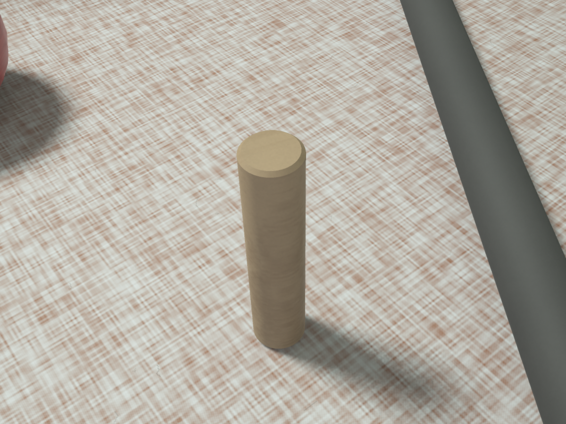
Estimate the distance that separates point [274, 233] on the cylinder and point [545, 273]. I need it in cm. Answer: Roughly 9.5 centimetres in a straight line.
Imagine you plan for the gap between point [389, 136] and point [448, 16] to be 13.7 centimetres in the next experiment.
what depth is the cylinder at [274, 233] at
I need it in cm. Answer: I'd estimate 18.7 centimetres.
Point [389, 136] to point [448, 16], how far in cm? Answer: The distance is about 7.1 centimetres.
